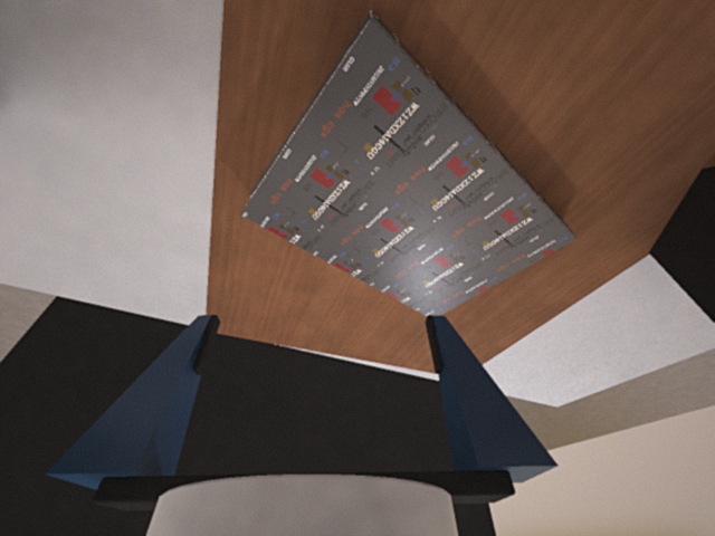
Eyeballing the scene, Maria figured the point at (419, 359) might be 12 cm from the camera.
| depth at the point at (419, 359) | 43.8 cm |
